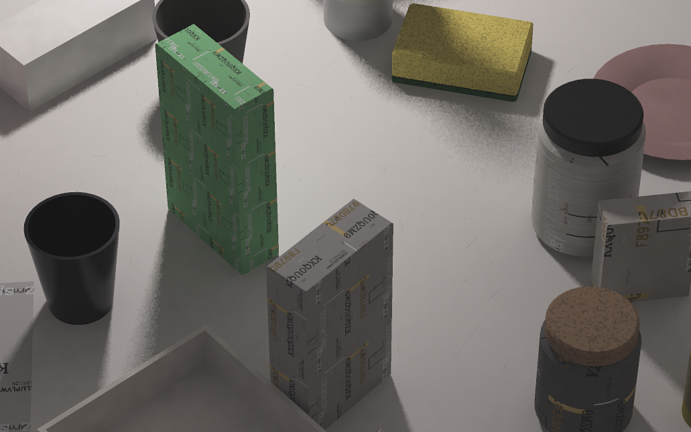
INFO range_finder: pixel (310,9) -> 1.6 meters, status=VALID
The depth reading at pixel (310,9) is 1.6 meters.
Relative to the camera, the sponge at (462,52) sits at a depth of 1.53 meters.
